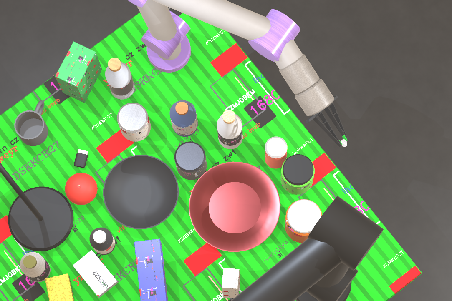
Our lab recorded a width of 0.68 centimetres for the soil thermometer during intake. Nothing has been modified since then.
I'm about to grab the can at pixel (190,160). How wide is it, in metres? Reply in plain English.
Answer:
0.07 meters wide.
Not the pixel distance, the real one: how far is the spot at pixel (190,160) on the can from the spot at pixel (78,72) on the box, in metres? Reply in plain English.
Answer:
About 0.34 meters.
